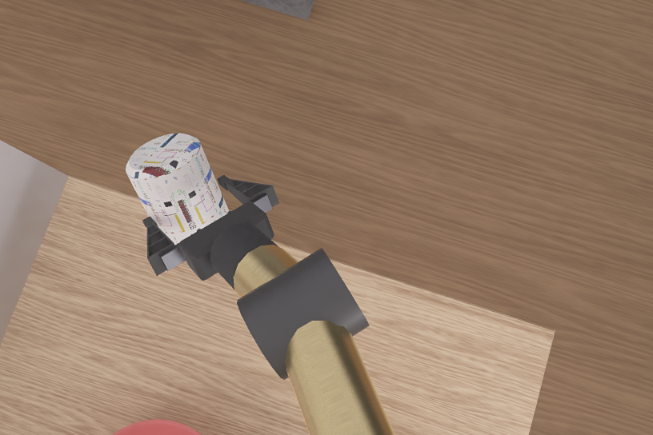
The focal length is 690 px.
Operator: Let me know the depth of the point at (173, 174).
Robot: approx. 694 mm
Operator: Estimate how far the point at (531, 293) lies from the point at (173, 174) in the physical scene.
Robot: approx. 1394 mm
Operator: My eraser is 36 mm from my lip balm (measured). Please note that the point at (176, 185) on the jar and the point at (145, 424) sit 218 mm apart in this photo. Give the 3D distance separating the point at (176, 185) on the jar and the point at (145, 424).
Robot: 218 mm
